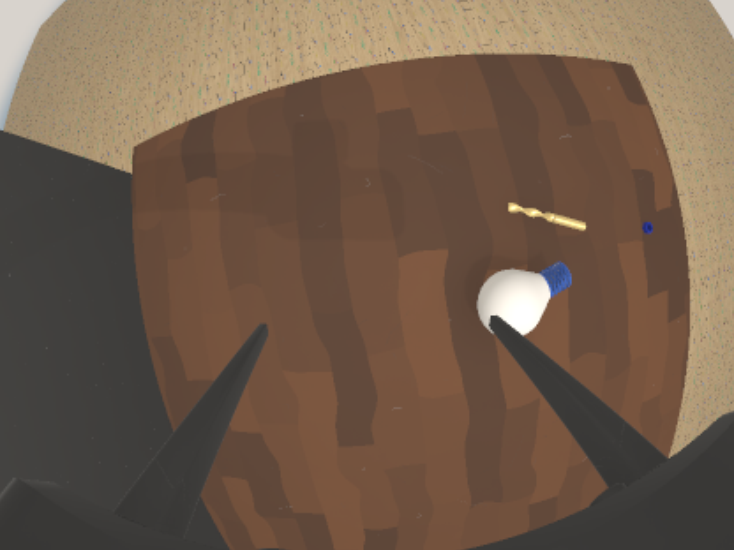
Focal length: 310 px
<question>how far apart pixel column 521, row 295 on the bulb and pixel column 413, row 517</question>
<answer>29.3cm.</answer>
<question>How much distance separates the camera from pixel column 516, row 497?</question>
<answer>27.8cm.</answer>
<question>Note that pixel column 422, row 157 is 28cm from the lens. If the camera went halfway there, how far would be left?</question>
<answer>14cm.</answer>
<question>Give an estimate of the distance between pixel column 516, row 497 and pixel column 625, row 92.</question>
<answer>54.1cm.</answer>
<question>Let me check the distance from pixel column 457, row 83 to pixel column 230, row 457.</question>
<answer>51cm.</answer>
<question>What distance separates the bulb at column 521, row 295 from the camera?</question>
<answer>22cm.</answer>
